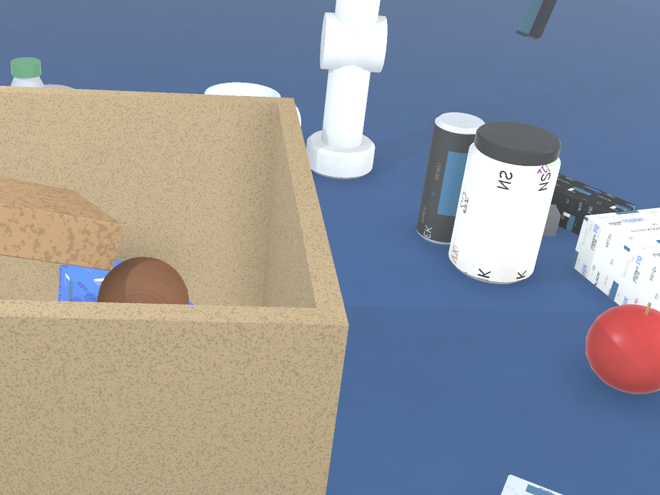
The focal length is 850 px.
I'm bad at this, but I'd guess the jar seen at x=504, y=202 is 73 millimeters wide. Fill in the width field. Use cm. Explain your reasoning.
Distance from the camera ≈ 82.4 cm
Opposite edges: (461, 191), (547, 213)
Apparent size = √((547 - 461)² + (213 - 191)²) = 89 px
Real size = distance from the camera · apparent size / focal length = 82.4 · 89 / 850 = 8.6 cm
